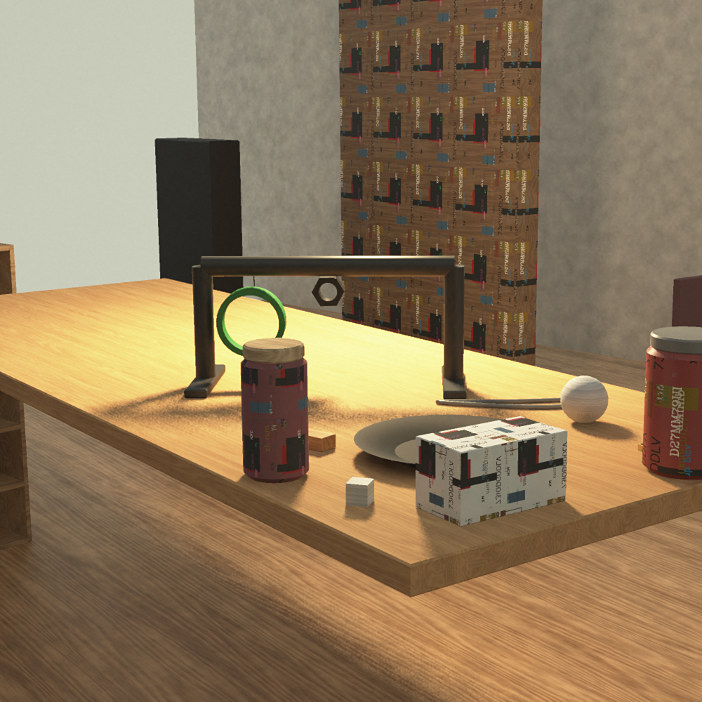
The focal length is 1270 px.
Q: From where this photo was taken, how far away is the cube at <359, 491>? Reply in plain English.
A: The scene depth at the cube at <359, 491> is 121.9 centimetres.
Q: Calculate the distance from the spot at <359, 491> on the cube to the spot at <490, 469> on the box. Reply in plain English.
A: The spot at <359, 491> on the cube and the spot at <490, 469> on the box are 13.2 centimetres apart.
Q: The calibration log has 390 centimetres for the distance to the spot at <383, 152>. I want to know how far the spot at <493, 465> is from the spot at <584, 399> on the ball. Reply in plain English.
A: Straight-line distance, the spot at <584, 399> on the ball to the spot at <493, 465>: 35.3 centimetres.
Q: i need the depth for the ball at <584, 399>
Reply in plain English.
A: Measured from the camera, the ball at <584, 399> is 149.3 centimetres away.
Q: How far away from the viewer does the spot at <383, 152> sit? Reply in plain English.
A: The camera sees the spot at <383, 152> at a depth of 390 centimetres.
